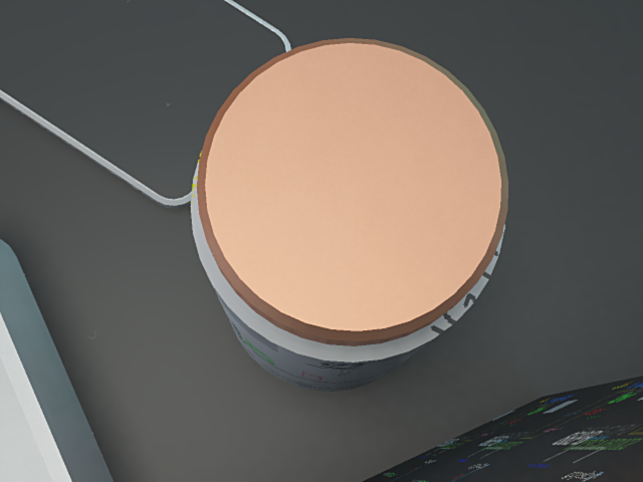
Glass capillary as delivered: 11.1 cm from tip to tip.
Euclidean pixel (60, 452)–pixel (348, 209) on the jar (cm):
12.8
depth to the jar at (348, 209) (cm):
22.8
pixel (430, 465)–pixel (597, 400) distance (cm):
5.8
